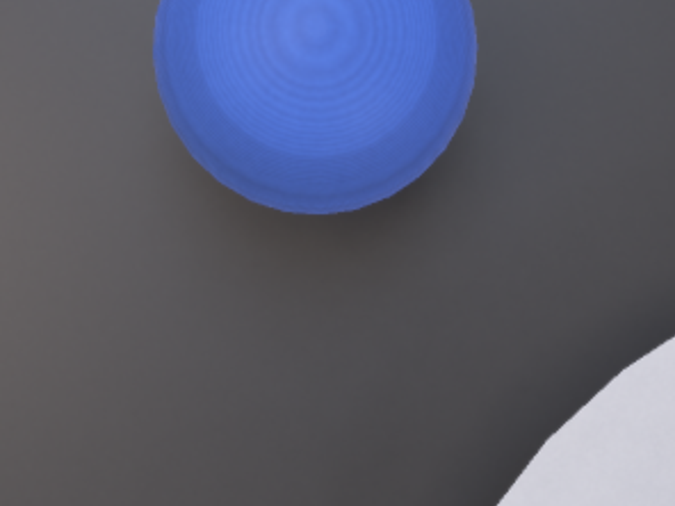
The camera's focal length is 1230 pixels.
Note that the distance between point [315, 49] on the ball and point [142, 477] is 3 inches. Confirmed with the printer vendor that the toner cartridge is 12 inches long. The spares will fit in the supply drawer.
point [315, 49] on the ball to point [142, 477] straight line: 3 inches
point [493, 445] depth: 7 inches
